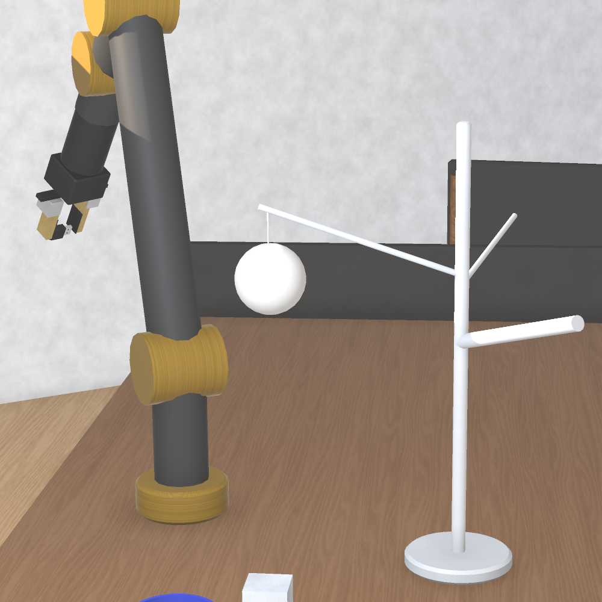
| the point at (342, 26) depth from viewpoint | 482 cm |
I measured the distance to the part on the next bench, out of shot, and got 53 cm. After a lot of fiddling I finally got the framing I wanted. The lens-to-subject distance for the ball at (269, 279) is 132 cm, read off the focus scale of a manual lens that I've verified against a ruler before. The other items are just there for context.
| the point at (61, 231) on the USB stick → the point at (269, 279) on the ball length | 59 cm |
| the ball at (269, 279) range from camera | 132 cm |
